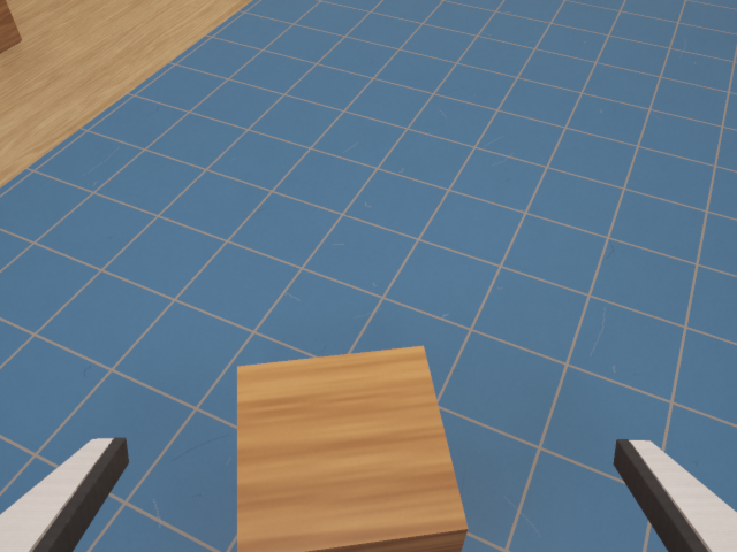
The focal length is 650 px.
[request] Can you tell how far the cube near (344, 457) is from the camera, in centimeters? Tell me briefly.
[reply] 13.5 centimeters, roughly.
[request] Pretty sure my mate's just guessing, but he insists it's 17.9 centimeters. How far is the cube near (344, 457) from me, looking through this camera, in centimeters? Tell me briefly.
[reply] Maybe 13.5 centimeters.
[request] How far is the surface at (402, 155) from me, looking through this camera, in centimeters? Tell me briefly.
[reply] Looks like 27.7 centimeters.
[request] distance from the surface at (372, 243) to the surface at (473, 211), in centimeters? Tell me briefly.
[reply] Around 4.4 centimeters, point to point.
